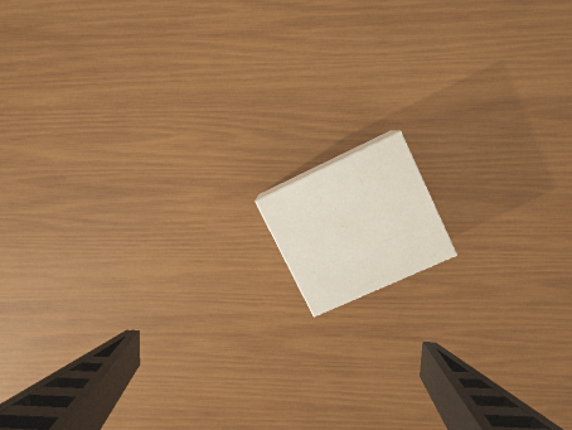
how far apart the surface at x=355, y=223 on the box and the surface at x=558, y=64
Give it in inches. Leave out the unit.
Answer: 5.6
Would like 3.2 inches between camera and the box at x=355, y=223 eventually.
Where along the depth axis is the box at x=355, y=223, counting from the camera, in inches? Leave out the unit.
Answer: 7.8
